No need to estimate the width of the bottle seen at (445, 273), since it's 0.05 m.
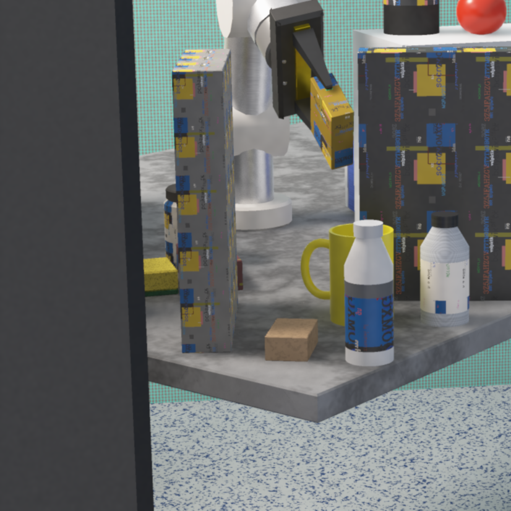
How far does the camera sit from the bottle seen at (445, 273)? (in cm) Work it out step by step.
True span: about 5.0 cm (your figure)
Edge pixels: (420, 269), (469, 269)
Span in pixels = 469 - 420 = 49 px
Focal length: about 1630 px
Distance = focal length * true span / span in pixels = 1630 * 5.0 / 49 = 166.3 cm
